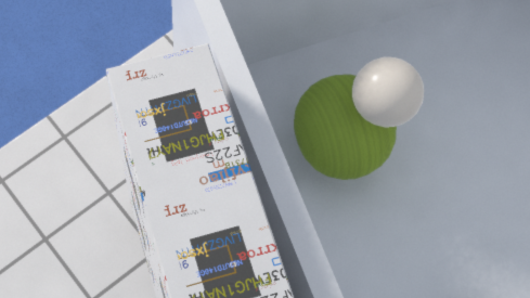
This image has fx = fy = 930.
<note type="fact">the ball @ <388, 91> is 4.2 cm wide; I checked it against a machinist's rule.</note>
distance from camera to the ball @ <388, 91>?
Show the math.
Real span ≈ 4.2 cm (as stated)
Edge pixels: (352, 92), (423, 92)
Span in the image = 423 - 352 = 71 px
Distance = focal length · real span / span in the image = 930 · 4.2 / 71 = 55.0 cm
